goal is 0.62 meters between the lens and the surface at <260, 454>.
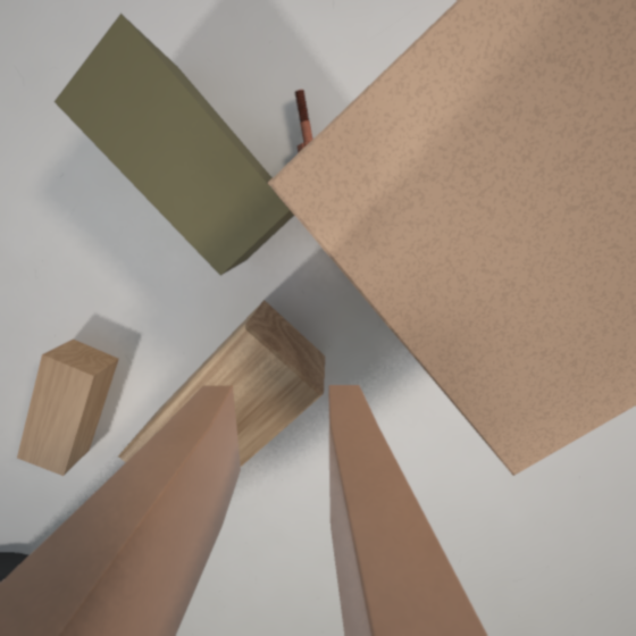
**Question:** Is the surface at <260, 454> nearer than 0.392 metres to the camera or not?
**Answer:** Yep

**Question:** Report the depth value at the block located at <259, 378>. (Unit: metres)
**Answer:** 0.159 metres

